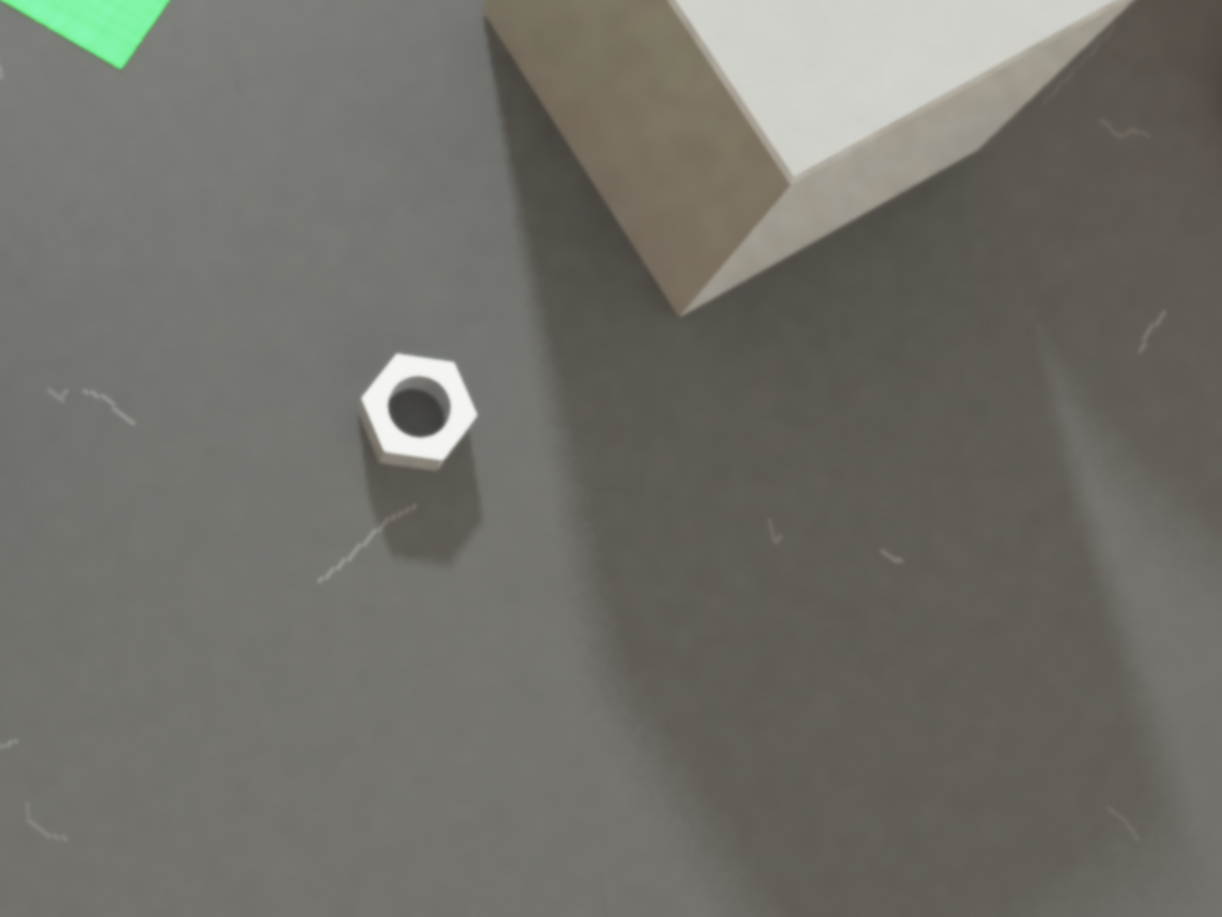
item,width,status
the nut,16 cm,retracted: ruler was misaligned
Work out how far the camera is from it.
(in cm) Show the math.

Physical size ≈ 1.3 cm
Endpoints: (375, 381), (454, 442)
Size in the image = √((454 − 375)² + (442 − 381)²) = 100 px
Focal length ≈ 2000 px
Depth = focal length × physical size / size in the image = 2000 × 1.3 / 100 = 26.0 cm
